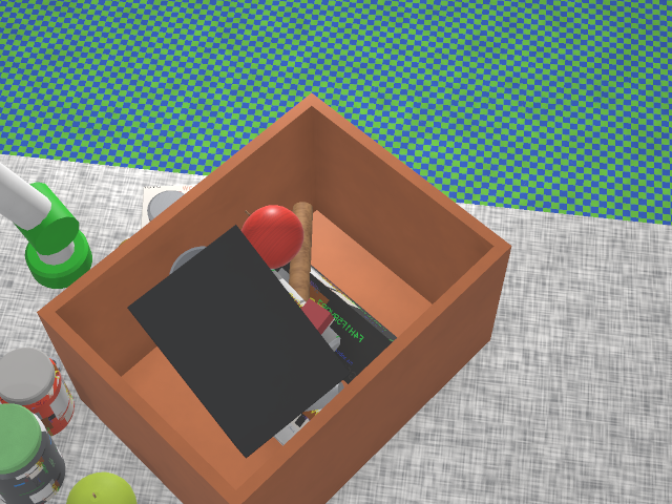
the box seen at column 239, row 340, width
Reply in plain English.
The box seen at column 239, row 340 measures 0.13m across.
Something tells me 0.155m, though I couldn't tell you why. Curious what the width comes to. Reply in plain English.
Edge to edge, the box seen at column 239, row 340 spans 0.13m.
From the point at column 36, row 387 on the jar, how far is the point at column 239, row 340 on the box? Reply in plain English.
A string stretched from the point at column 36, row 387 on the jar to the point at column 239, row 340 on the box would measure 0.29m.
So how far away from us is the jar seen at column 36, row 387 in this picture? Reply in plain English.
In camera coordinates, the jar seen at column 36, row 387 has a depth of 1.24m.
